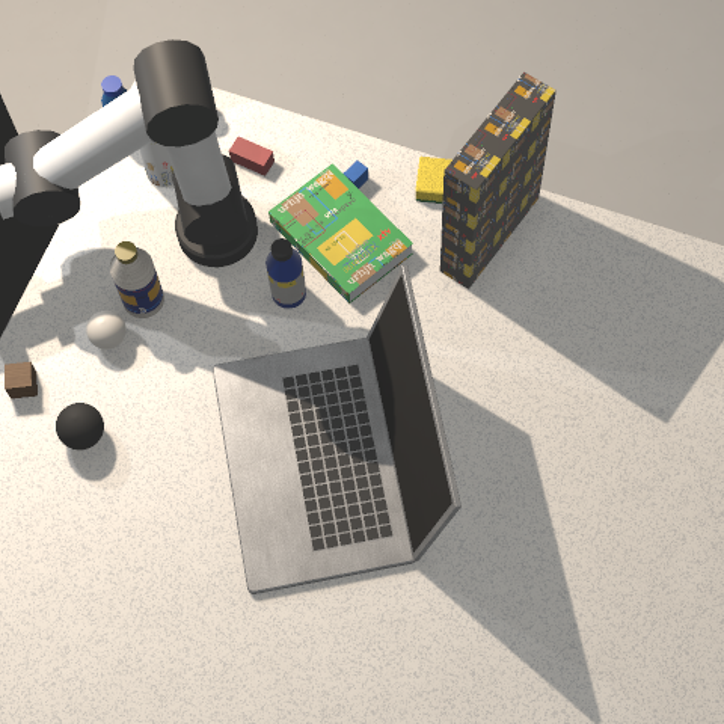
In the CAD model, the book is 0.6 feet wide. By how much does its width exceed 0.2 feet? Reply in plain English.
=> Going by the figure you gave, it's 0.4 feet.
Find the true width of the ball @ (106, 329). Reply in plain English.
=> The physical width of the ball @ (106, 329) comes out to 0.2 feet.
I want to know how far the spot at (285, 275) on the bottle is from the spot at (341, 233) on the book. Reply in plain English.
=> Straight-line distance, the spot at (285, 275) on the bottle to the spot at (341, 233) on the book: 0.5 feet.
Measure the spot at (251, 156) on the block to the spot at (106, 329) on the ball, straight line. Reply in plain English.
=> The segment joining the spot at (251, 156) on the block and the spot at (106, 329) on the ball has a length of 1.1 feet.
